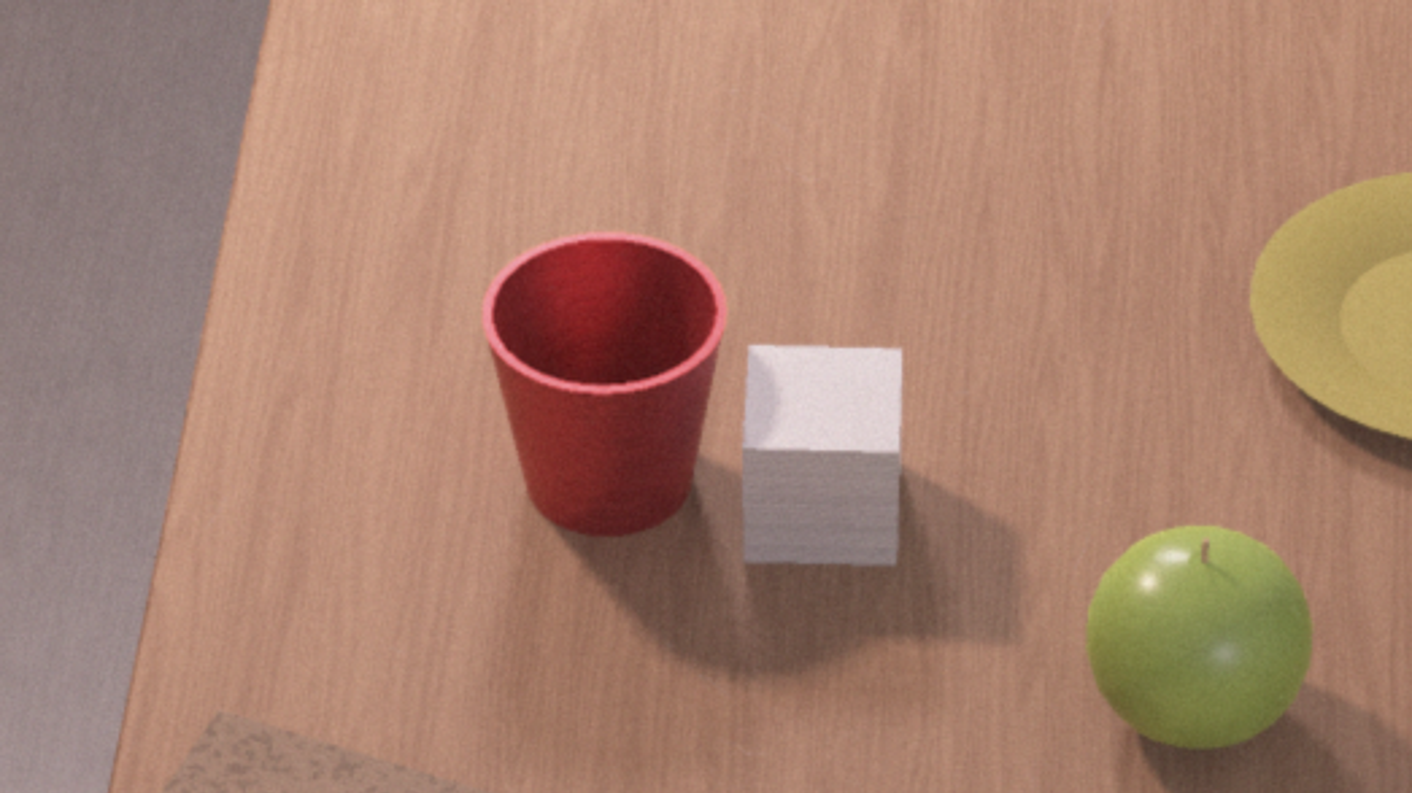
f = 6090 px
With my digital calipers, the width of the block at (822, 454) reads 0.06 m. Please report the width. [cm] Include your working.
Actual span = 6.0 cm (as stated)
No estimate is needed, so the answer is 6.0 cm.
